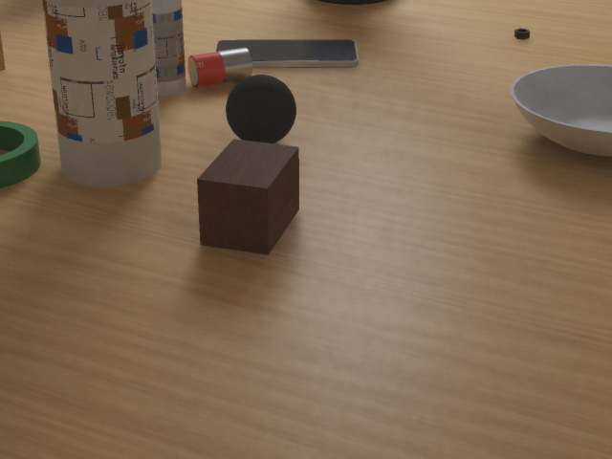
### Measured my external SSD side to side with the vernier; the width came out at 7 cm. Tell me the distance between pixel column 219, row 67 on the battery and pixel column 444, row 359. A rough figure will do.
I get 53 cm.

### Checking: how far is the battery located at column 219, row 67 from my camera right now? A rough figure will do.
The depth is 111 cm.

